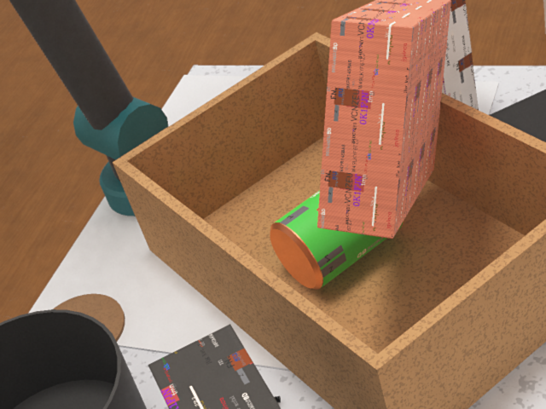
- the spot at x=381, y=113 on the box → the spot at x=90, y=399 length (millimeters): 391
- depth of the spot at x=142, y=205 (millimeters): 1000
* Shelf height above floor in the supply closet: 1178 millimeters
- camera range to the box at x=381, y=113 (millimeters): 756
